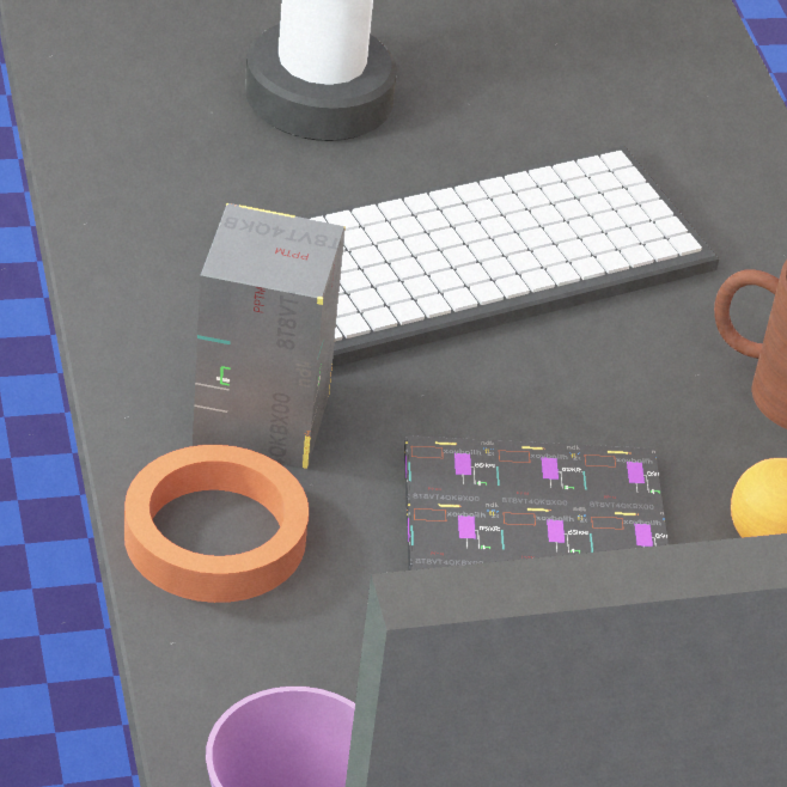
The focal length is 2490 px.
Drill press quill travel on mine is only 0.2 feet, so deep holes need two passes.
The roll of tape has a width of 0.3 feet.
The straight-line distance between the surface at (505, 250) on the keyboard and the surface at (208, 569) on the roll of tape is 1.2 feet.
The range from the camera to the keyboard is 5.4 feet.
